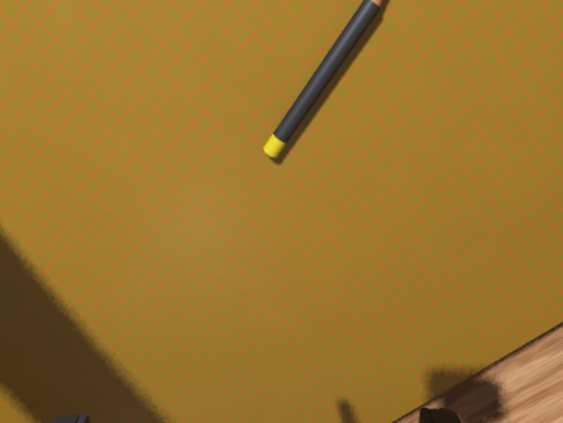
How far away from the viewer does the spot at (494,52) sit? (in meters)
Somewhere near 0.295 meters.
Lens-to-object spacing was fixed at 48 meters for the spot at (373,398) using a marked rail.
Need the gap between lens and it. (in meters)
That 48 meters doesn't fit this picture. I'd estimate 0.424 meters.
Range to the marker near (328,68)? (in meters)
Roughly 0.292 meters.
